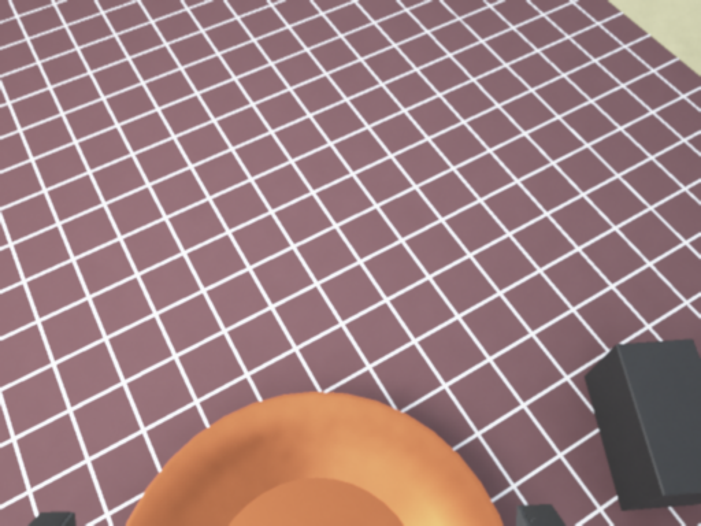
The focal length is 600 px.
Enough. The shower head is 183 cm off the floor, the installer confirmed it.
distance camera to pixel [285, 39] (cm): 53
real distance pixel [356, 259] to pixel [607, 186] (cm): 20
